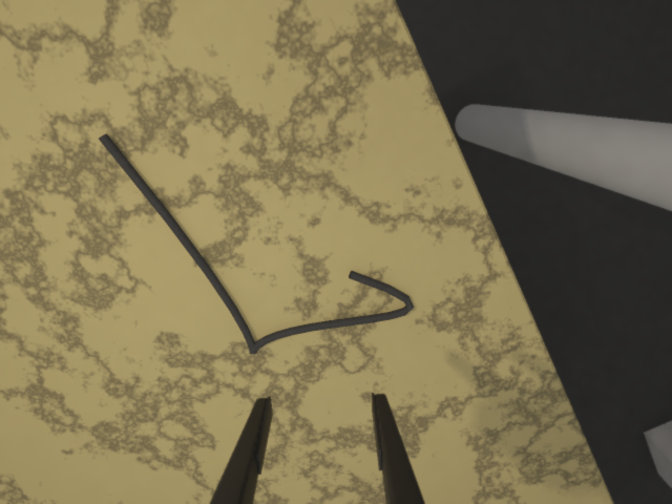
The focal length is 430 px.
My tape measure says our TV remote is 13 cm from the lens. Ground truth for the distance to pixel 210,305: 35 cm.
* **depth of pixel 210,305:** 35 cm
